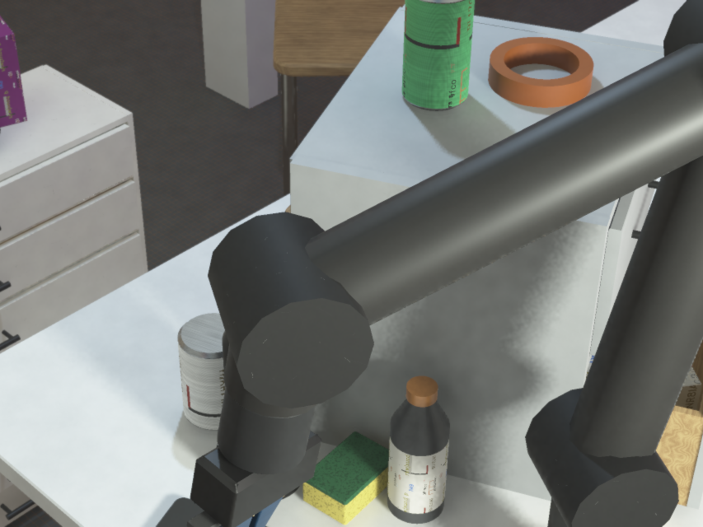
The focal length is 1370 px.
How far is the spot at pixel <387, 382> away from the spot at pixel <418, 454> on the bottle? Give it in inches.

3.8

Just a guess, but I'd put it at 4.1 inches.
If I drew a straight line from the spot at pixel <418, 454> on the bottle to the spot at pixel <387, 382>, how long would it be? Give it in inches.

3.8

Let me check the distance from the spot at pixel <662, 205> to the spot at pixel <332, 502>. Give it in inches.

20.3

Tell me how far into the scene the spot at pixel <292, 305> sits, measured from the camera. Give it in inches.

35.2

